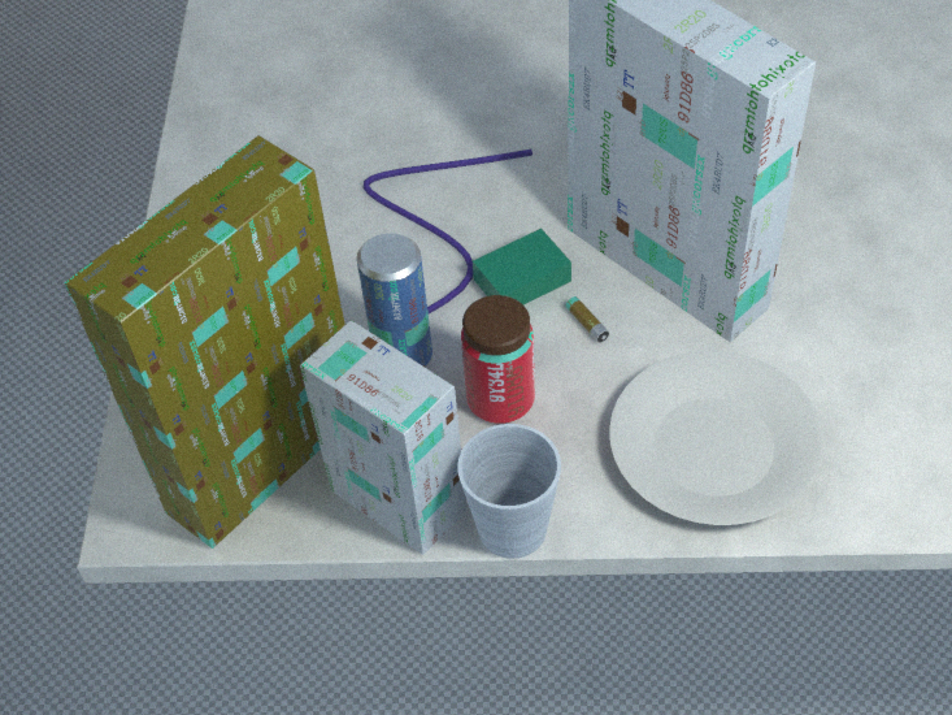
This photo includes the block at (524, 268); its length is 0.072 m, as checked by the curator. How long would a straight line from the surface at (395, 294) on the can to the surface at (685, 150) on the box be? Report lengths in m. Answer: Approximately 0.231 m.
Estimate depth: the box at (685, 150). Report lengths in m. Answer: Approximately 0.996 m.
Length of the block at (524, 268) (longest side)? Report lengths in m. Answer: 0.072 m.
